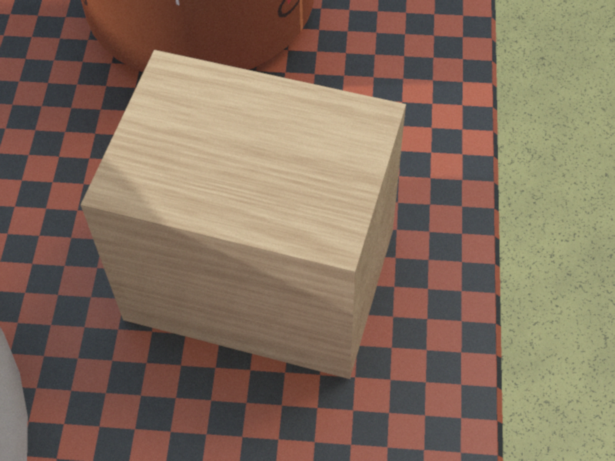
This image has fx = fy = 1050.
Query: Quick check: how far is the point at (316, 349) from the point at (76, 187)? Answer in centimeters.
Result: 10.4 cm
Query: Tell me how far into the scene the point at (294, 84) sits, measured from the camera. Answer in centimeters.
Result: 28.3 cm
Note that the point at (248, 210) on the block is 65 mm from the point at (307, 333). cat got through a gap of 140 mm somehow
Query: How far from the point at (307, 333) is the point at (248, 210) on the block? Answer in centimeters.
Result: 6.5 cm
